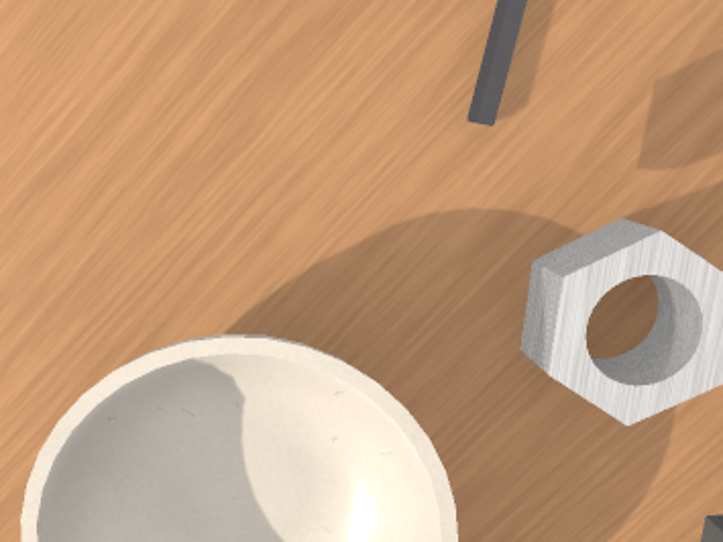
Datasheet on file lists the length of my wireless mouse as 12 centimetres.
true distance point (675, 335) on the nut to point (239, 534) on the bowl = 9.6 centimetres
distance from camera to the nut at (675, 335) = 17.4 centimetres
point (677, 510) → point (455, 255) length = 7.5 centimetres
